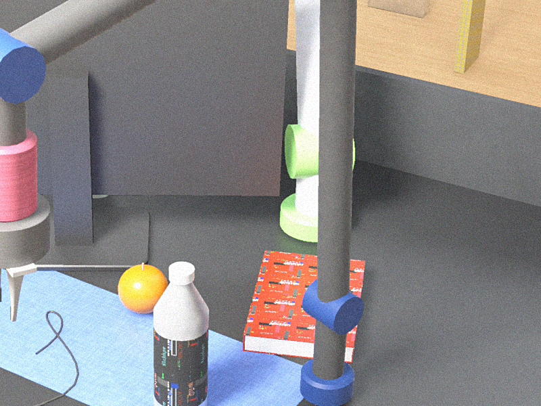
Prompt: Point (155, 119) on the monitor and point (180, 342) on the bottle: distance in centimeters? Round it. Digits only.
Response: 42

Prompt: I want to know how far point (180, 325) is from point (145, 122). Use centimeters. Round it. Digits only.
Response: 42

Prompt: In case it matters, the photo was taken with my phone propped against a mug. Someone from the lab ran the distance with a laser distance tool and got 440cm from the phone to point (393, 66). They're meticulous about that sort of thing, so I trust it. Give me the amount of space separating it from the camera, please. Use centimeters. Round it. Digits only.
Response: 440

